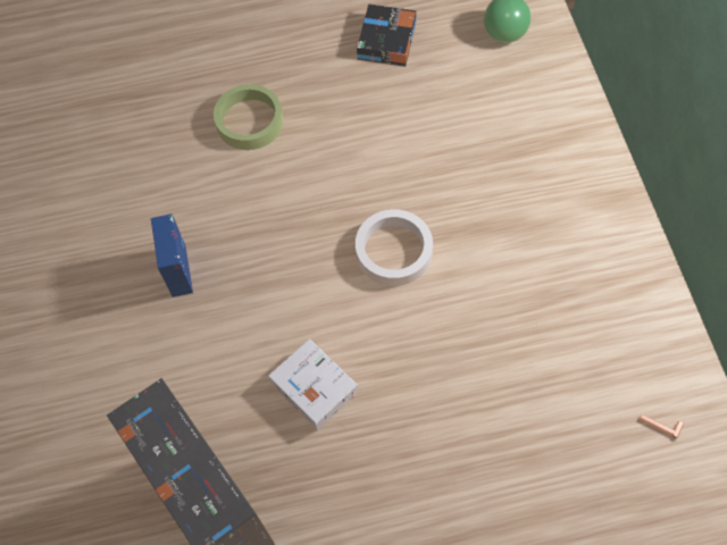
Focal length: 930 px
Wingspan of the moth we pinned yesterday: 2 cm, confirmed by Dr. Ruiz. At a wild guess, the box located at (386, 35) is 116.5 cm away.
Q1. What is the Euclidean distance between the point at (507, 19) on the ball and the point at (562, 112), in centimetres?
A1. About 15 cm.

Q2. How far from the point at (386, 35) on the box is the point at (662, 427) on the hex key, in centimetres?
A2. About 64.9 cm.

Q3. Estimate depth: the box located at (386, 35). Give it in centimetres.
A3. About 132.3 cm.

